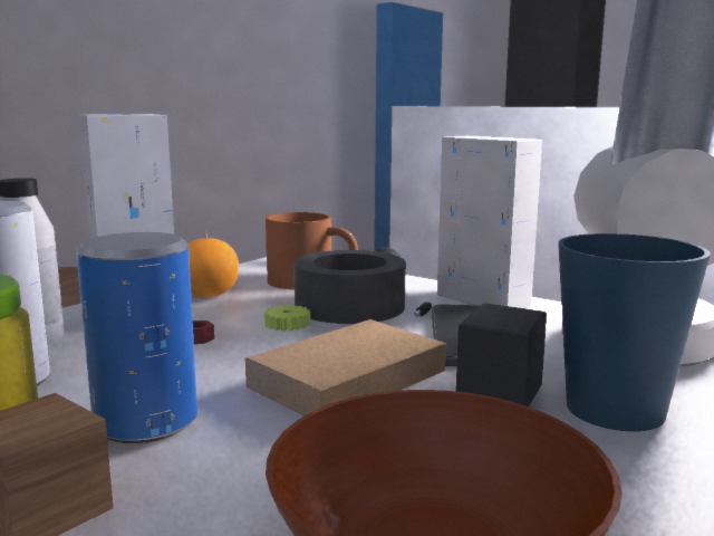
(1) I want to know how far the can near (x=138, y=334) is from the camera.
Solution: 404 millimetres
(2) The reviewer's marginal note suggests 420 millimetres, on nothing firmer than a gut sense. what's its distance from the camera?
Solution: 404 millimetres
